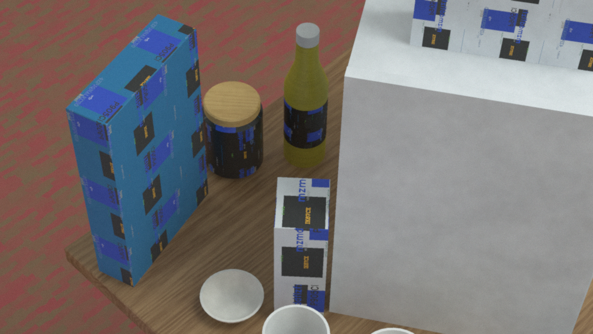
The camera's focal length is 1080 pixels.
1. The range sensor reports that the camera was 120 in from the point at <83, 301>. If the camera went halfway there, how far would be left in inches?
60 in.
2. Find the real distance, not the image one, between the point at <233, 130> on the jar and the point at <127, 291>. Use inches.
~12.3 in.
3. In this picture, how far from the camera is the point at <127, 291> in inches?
~67.2 in.
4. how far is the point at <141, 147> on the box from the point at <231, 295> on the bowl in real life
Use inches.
~11.8 in.
